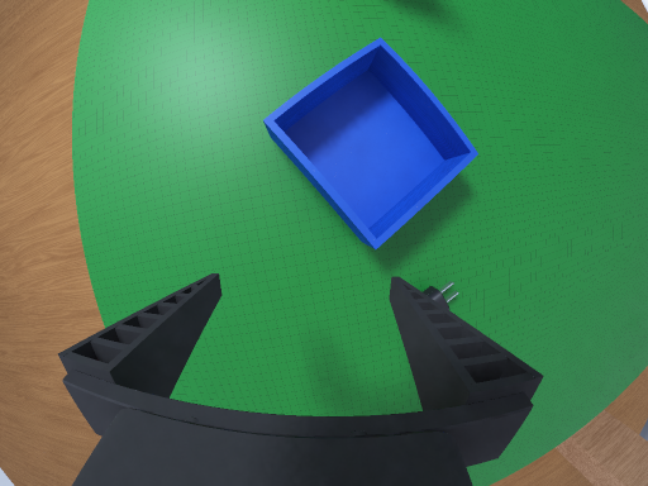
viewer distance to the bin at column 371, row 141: 25 cm
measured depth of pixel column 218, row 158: 24 cm
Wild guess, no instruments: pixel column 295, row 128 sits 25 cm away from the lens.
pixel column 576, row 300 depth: 30 cm
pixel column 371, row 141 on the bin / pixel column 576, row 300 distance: 37 cm
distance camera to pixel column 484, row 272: 28 cm
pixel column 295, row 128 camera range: 24 cm
